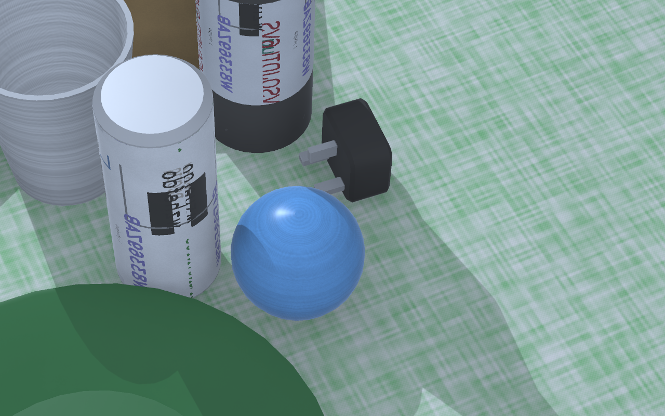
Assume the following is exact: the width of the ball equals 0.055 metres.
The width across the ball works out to 0.055 metres.
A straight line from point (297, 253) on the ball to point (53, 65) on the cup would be 0.157 metres long.
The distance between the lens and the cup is 0.701 metres.
